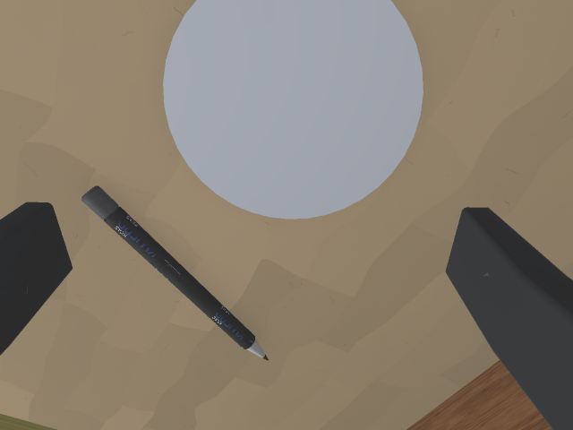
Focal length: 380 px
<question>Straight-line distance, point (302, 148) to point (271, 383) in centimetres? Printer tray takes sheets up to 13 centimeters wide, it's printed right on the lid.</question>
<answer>~16.6 cm</answer>
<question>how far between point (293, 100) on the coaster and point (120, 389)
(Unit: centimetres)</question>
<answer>~22.6 cm</answer>
